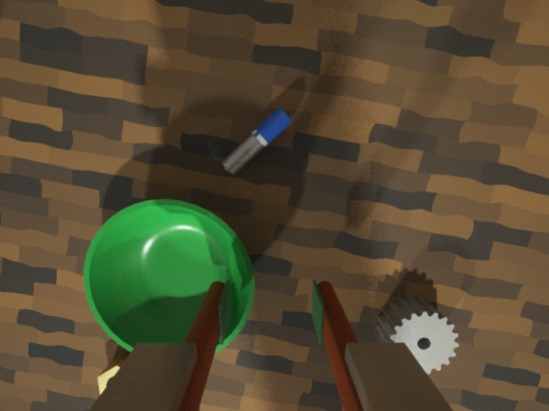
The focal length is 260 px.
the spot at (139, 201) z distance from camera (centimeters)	15.4
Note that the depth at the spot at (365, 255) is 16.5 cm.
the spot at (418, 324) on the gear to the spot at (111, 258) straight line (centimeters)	18.2
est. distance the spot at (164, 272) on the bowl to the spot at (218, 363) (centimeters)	7.4
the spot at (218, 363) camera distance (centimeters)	17.8
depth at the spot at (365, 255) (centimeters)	16.5
